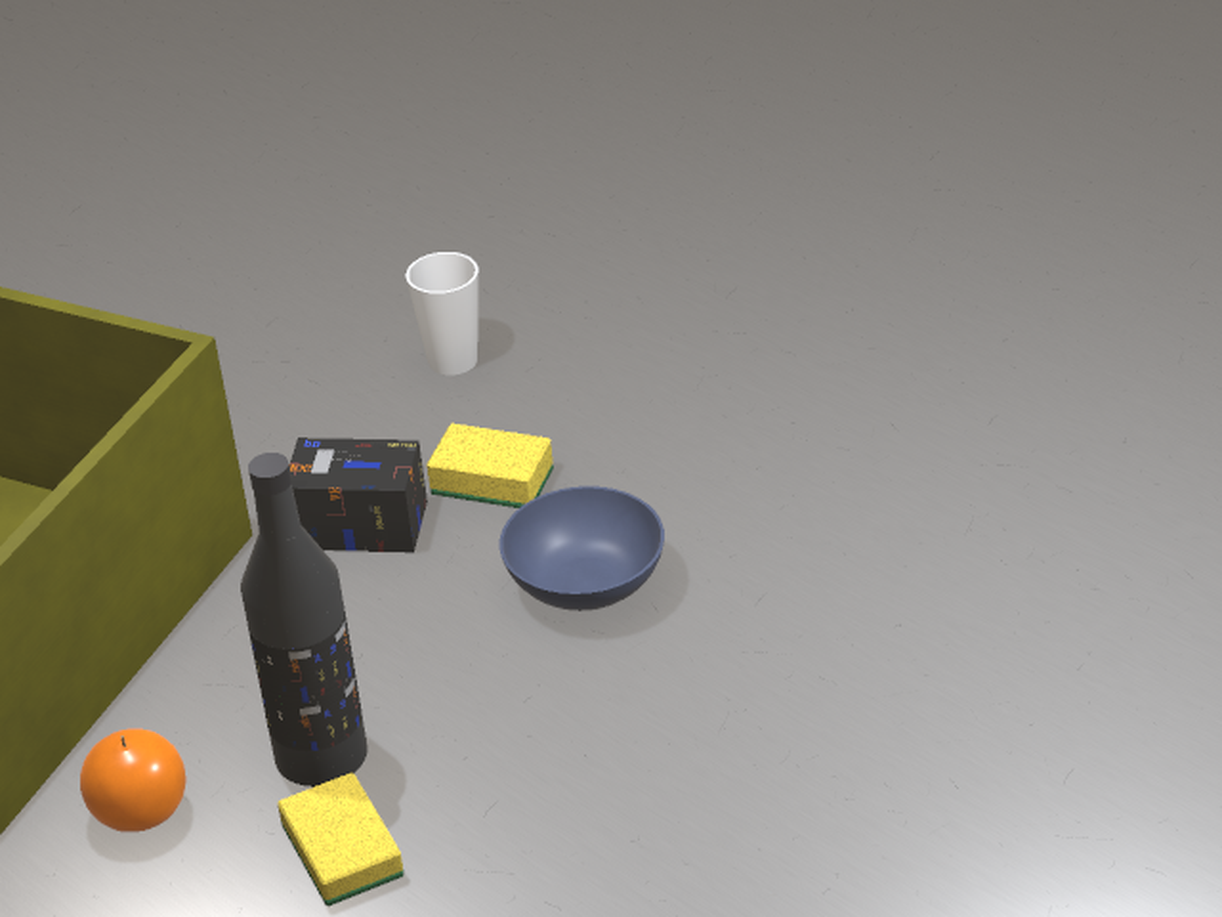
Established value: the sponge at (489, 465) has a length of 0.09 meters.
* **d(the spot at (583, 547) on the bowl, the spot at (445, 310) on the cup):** 0.26 meters.
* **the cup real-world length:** 0.1 meters.
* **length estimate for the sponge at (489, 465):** 0.09 meters.
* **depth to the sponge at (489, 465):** 2.05 meters.
